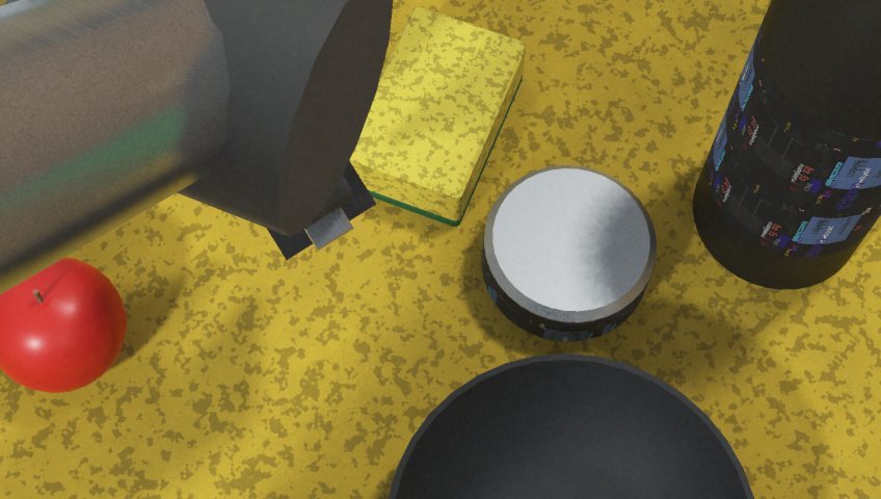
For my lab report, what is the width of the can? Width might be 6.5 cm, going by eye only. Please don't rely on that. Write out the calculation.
Depth ≈ 66.5 cm
Opposite edges: (484, 237), (651, 270)
Span in pixels = sqrt((651 - 484)^2 + (270 - 237)^2) = 170 px
Focal length ≈ 1370 px
Real span = depth * span in pixels / focal length = 66.5 * 170 / 1370 = 8.3 cm
